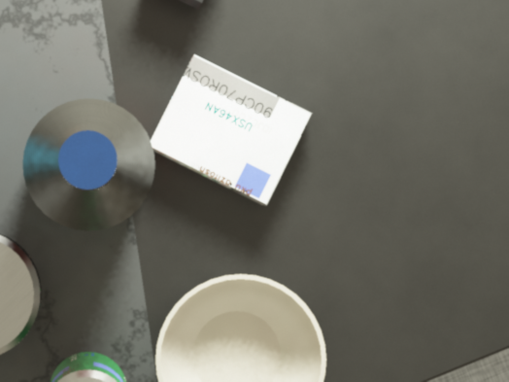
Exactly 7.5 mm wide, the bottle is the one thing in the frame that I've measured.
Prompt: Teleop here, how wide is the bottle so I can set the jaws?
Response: It looks closer to 7.5 cm, so I'd double-check that 7.5 mm.

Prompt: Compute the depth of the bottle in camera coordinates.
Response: 88.8 cm

